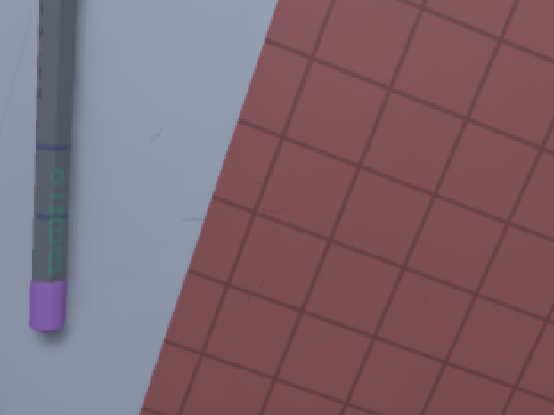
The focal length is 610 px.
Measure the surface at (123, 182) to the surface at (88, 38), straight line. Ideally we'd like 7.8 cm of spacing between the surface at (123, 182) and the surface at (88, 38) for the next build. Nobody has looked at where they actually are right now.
About 3.7 cm.
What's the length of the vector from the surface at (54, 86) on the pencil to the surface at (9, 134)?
About 2.2 cm.
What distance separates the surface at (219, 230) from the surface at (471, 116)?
About 7.3 cm.
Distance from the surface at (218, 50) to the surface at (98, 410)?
About 10.5 cm.
